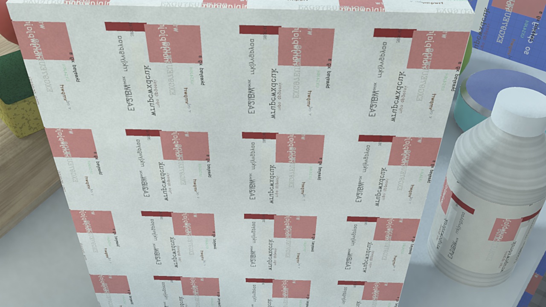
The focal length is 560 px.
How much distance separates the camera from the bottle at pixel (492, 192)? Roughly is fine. 13 inches
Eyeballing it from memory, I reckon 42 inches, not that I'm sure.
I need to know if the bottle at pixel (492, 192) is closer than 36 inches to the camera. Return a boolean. True
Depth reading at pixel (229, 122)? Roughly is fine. 9 inches
